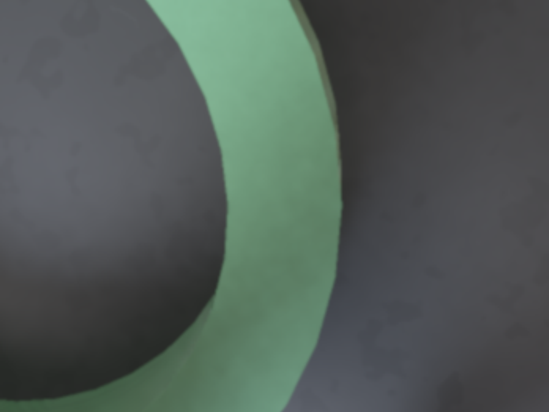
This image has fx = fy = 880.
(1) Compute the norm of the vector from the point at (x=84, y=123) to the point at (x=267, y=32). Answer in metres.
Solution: 0.04 m
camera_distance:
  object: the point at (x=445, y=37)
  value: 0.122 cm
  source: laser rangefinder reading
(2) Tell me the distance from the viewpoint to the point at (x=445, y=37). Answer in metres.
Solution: Roughly 0.122 m. The 0.122 cm figure must have the wrong number or unit.
